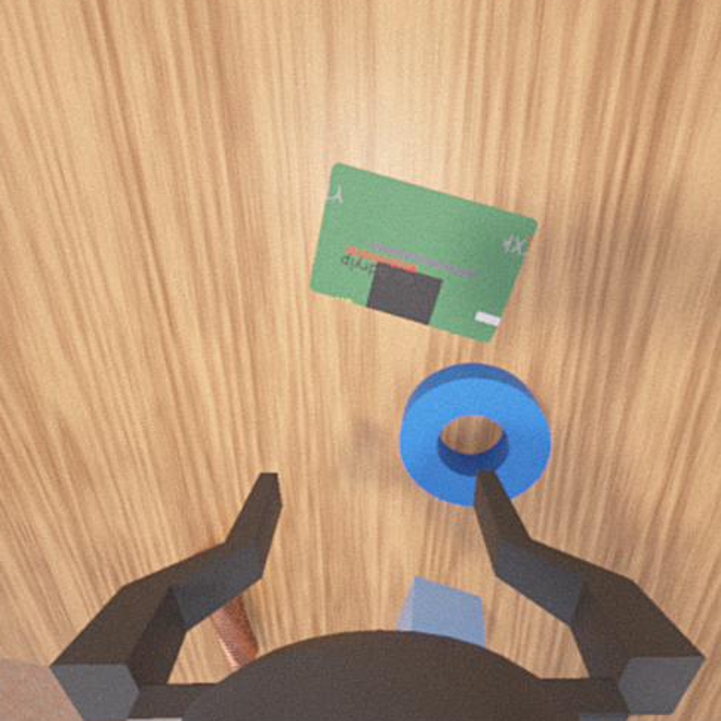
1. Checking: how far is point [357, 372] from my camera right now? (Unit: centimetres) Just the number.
19
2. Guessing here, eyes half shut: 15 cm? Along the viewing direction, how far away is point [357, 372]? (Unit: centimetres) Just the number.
19
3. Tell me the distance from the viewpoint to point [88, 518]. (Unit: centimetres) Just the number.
27
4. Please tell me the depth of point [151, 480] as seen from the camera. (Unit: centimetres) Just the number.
24
